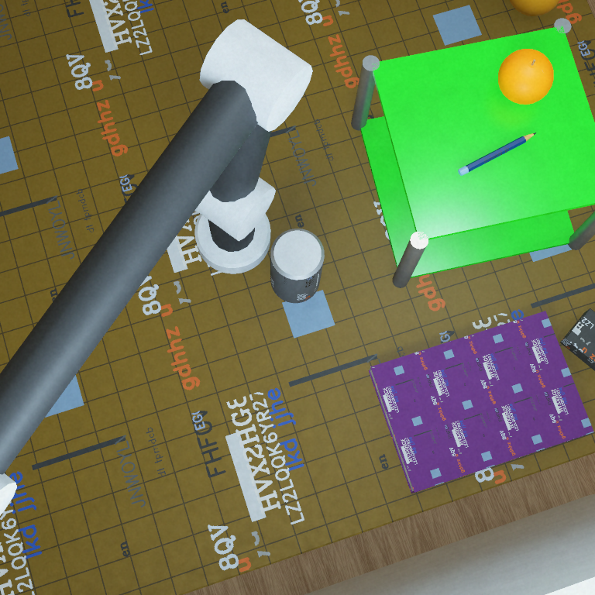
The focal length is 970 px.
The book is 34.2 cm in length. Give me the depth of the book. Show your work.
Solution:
Real size ~ 34.2 cm (from the question)
Endpoints: (390, 430), (568, 370)
Size in pixels = sqrt((568 - 390)**2 + (430 - 370)**2) = 188 px
Distance = focal length * real size / size in pixels = 970 * 34.2 / 188 = 176.5 cm
